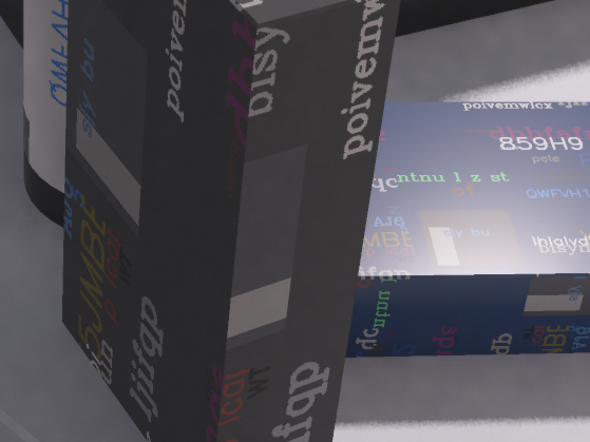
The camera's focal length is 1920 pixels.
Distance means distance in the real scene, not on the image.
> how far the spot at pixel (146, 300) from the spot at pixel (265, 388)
45 mm
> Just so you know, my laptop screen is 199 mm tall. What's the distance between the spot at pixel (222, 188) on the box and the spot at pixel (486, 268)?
140 mm
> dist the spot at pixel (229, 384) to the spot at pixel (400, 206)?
121 mm
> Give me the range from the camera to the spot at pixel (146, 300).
534 mm
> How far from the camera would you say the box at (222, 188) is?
471 mm
